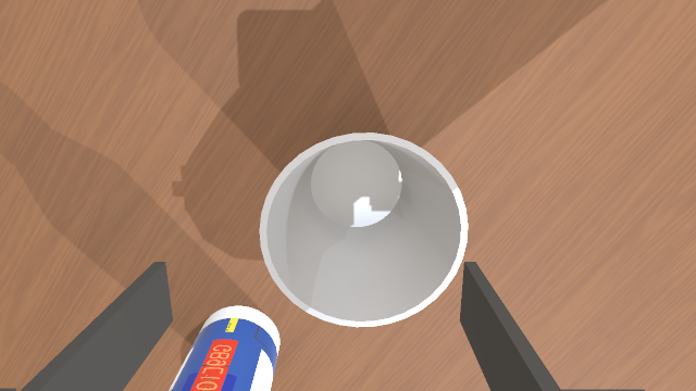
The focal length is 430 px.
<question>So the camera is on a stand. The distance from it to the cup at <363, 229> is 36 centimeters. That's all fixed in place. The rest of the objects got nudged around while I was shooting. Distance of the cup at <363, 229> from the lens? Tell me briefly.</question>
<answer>Based on your figure, 36 centimeters.</answer>
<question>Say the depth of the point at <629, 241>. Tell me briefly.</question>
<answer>That's 38 centimeters.</answer>
